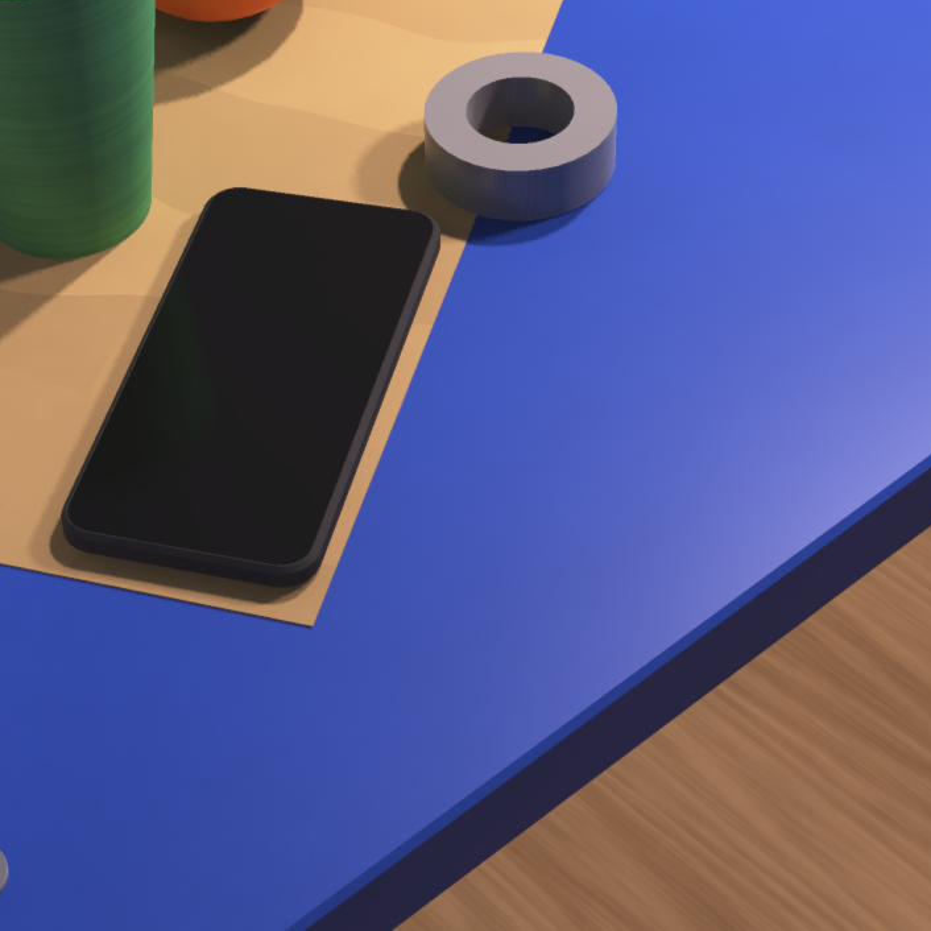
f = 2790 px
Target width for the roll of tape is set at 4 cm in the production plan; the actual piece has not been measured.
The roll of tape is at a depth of 81 cm.
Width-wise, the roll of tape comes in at 6 cm.
